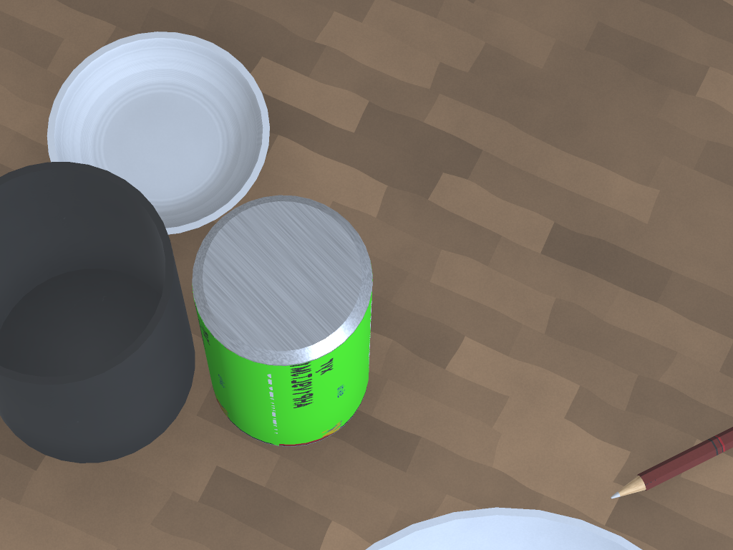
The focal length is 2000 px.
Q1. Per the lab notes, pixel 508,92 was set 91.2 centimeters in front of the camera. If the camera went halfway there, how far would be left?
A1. 45.6 centimeters

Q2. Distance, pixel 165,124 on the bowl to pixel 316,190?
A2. approximately 7.4 centimeters

